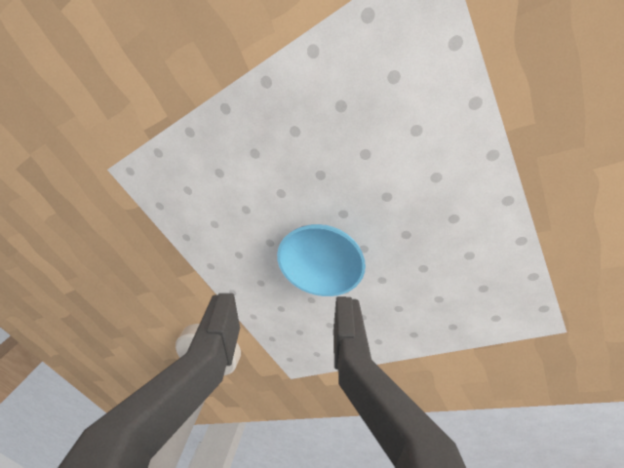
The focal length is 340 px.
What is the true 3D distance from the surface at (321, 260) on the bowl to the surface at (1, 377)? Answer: 49 inches.
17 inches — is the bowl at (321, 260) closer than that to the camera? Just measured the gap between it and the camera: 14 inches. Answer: Yes.
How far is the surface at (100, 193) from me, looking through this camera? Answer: 15 inches.
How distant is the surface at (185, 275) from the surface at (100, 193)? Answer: 5 inches.
